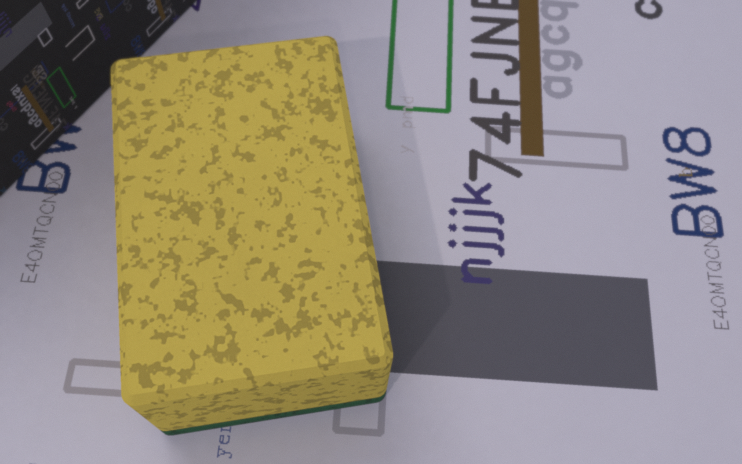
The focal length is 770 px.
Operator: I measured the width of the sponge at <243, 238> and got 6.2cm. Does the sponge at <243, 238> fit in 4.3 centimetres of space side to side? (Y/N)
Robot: N
